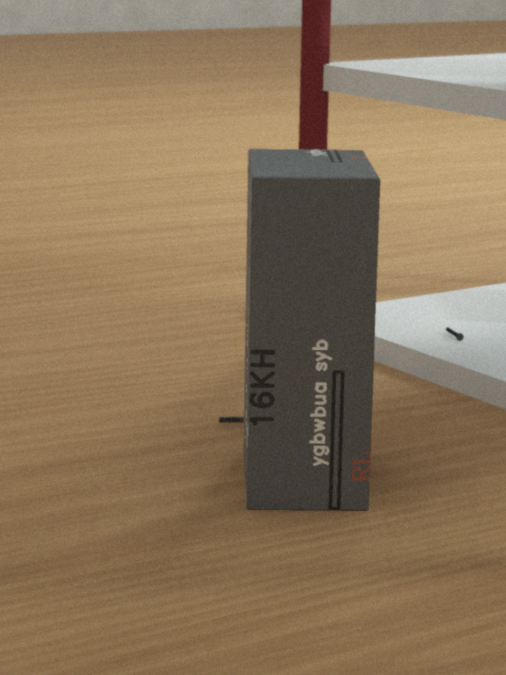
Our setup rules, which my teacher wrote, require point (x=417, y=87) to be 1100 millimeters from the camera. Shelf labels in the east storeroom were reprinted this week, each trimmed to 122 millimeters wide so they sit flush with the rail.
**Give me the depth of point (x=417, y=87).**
About 1031 millimeters

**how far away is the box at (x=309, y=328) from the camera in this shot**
About 805 millimeters

